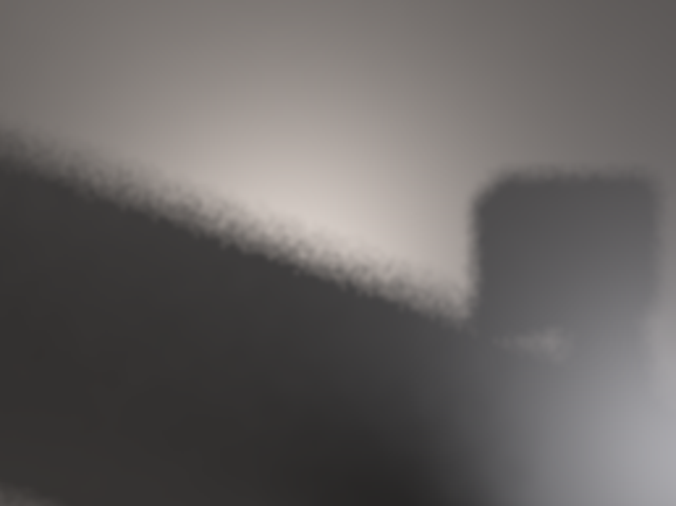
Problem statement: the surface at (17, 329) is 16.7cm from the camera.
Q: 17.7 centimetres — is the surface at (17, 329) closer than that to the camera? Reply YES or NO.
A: YES
